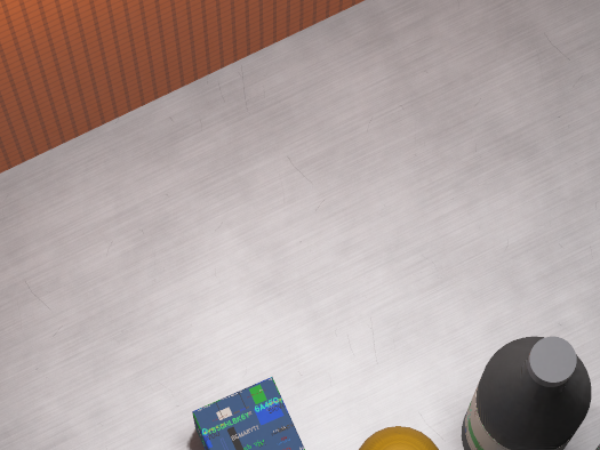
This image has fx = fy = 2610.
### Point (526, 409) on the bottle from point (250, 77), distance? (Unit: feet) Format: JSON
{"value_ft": 1.4}

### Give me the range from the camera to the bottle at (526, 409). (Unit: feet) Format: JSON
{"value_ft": 5.7}

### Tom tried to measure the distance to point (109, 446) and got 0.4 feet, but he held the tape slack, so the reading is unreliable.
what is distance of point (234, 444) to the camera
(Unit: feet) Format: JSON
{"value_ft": 6.1}

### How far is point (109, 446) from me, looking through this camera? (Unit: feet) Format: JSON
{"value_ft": 6.4}

